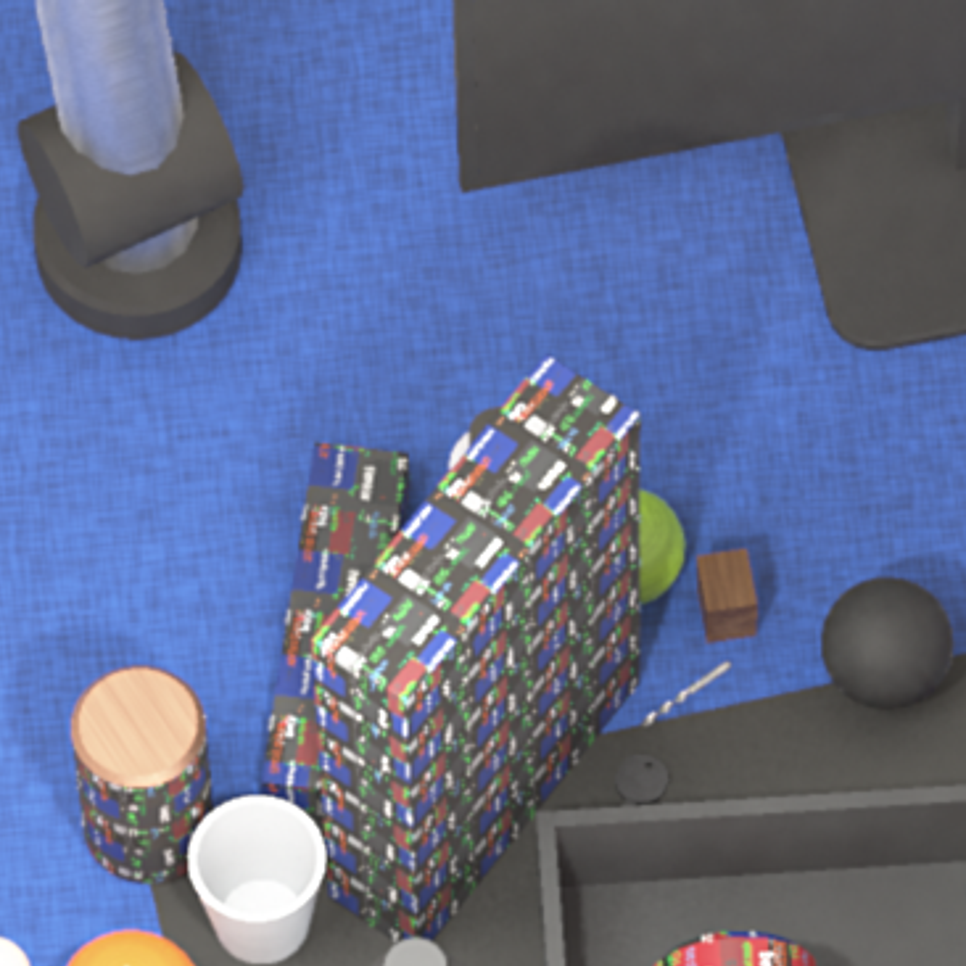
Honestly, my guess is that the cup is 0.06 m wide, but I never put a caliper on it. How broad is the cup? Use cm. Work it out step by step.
Depth: about 482.0 cm
Endpoints: (193, 880), (318, 880)
Span in pixels = 318 - 193 = 125 px
Focal length: about 9750 px
True span = depth * span in pixels / focal length = 482.0 * 125 / 9750 = 6.2 cm
